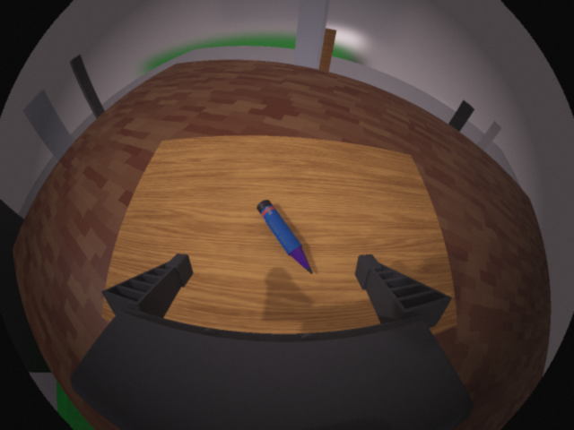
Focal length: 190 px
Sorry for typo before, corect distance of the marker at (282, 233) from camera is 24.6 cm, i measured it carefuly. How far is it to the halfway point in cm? Going by the figure you gave, it's 12.3 cm.
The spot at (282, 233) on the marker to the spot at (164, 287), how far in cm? Going straight from the spot at (282, 233) on the marker to the spot at (164, 287) covers 16.4 cm.
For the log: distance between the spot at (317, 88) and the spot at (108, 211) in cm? The direct distance between the spot at (317, 88) and the spot at (108, 211) works out to 68 cm.
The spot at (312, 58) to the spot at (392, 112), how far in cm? From the spot at (312, 58) to the spot at (392, 112) it is 111.8 cm.
